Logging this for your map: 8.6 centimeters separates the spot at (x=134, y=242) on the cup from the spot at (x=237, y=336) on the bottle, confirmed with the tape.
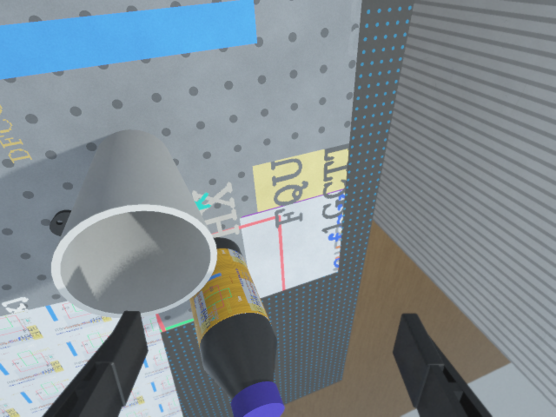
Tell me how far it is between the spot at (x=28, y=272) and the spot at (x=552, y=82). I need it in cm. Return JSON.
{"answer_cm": 60.4}
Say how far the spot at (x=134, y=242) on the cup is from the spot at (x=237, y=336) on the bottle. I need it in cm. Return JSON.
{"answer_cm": 8.6}
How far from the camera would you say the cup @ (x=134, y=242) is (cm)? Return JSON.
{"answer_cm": 19.4}
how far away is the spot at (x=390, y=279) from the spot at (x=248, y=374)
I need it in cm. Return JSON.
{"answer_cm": 208.6}
